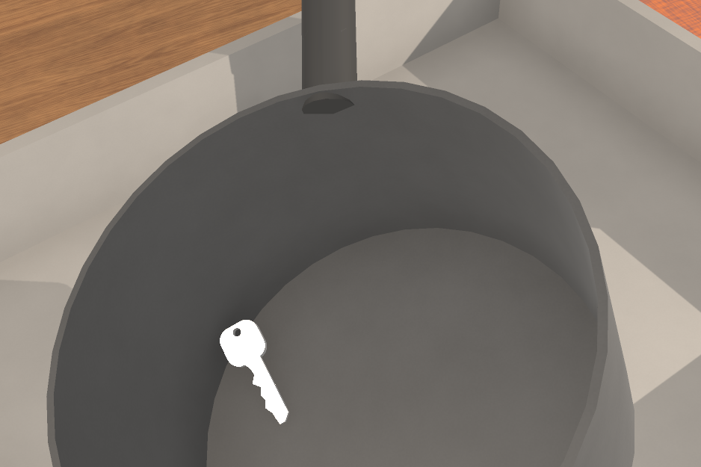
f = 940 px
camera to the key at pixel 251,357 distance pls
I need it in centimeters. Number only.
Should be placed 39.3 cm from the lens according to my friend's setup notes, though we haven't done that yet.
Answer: 43.1
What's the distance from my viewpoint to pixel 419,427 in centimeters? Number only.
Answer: 40.1
